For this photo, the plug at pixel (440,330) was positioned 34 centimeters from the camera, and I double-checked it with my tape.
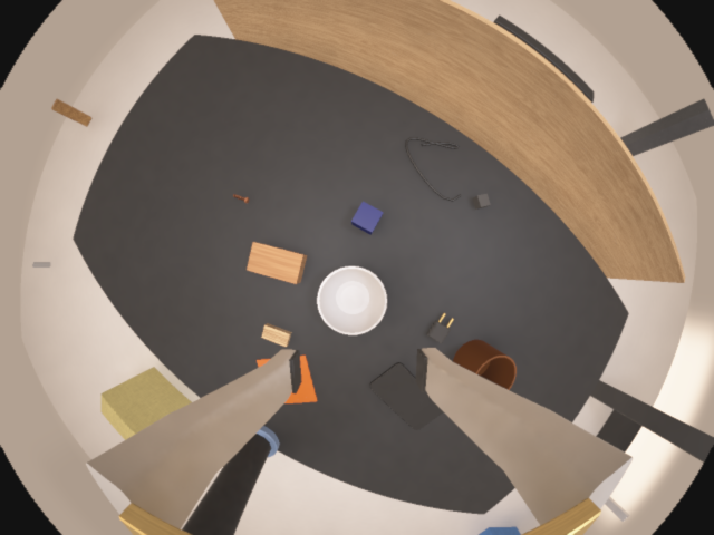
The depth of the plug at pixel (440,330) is 34 centimeters.
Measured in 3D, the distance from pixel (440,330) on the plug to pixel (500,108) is 41.2 centimeters.
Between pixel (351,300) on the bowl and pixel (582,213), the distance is 56.1 centimeters.
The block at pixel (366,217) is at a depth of 32 centimeters.
